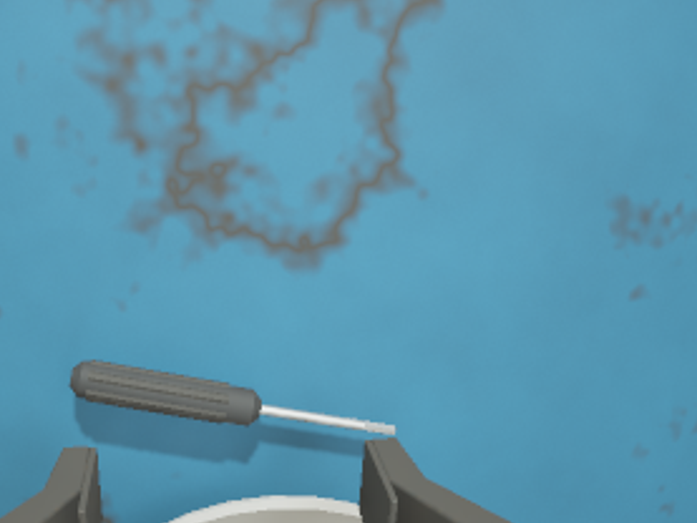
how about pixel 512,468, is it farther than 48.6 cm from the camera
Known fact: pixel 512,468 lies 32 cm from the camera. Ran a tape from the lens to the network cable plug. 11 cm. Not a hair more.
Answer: nope
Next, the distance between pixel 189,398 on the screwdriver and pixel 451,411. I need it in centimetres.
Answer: approximately 10.3 cm
